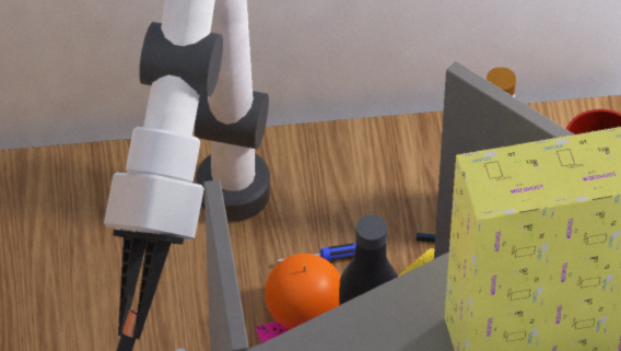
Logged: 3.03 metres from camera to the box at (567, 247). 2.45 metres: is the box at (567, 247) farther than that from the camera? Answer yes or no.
Yes.
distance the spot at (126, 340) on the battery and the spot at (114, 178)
0.21 metres.
